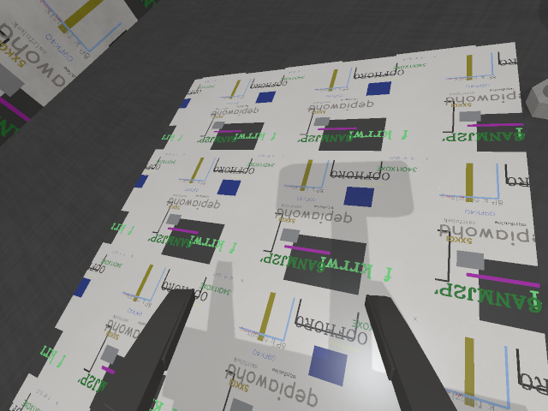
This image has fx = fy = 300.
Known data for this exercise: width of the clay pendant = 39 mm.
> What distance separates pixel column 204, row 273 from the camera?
Around 146 mm.
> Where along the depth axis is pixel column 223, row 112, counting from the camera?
Around 208 mm.
